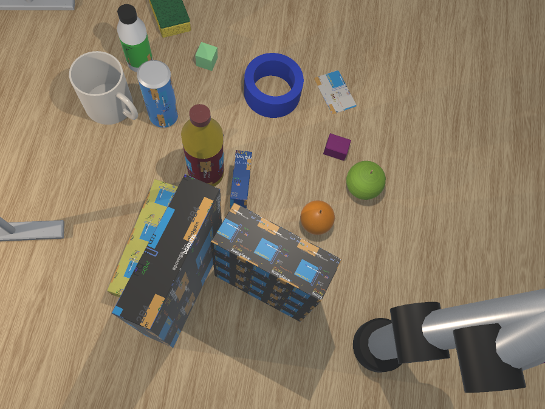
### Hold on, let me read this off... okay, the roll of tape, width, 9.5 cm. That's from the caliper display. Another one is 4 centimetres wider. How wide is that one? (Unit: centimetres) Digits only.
13.5

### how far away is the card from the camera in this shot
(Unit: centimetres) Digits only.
89.1

